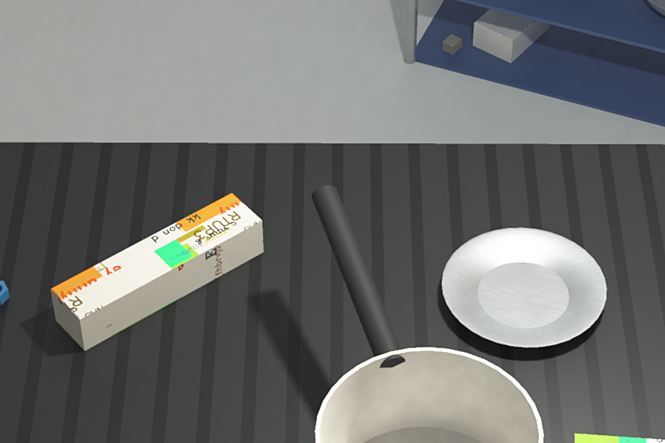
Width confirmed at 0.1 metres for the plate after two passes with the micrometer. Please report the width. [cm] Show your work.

Actual size ≈ 10.0 cm (from the question)
No estimate is needed, so the answer is 10.0 cm.
